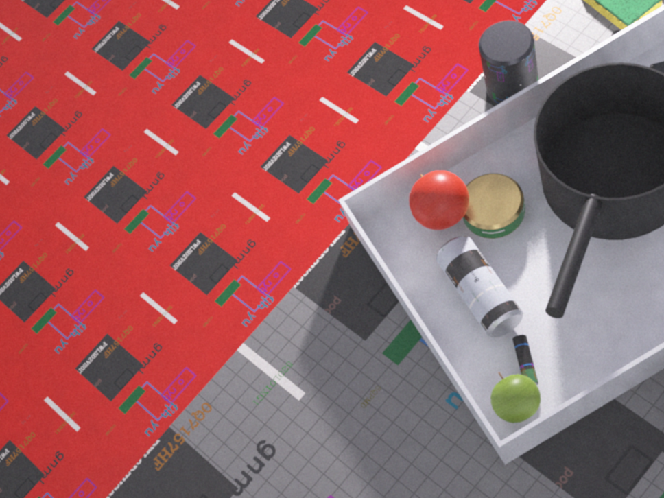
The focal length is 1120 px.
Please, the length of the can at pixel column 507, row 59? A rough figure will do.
About 0.1 m.
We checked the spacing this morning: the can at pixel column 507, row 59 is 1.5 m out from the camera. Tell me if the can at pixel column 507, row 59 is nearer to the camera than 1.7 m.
yes
